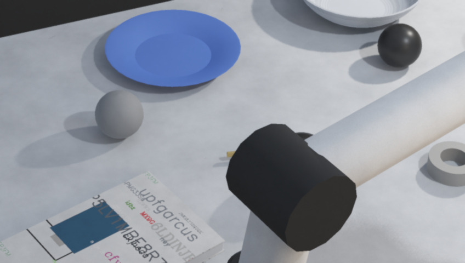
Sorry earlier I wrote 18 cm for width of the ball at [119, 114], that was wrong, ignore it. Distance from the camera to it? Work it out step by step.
True size ≈ 5.5 cm
Opposite edges: (95, 114), (143, 114)
Size in the image = 143 - 95 = 48 px
Focal length ≈ 1090 px
Distance from the camera = focal length * true size / size in the image = 1090 * 5.5 / 48 = 124.9 cm
